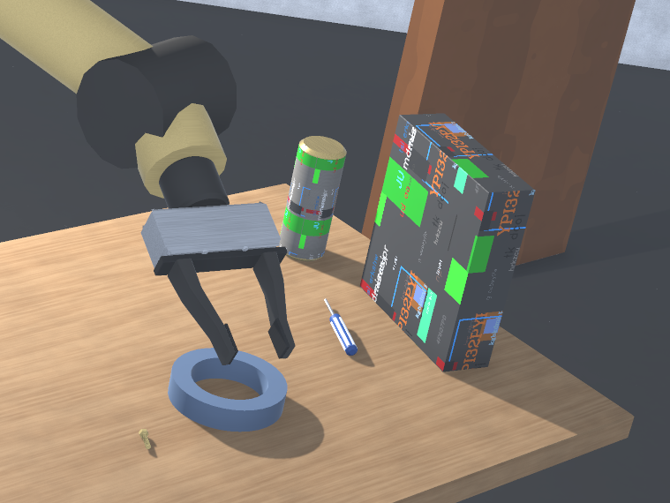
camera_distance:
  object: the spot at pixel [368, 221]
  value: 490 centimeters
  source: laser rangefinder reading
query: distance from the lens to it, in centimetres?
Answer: 490 centimeters.
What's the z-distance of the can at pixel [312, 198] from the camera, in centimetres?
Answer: 277 centimeters.
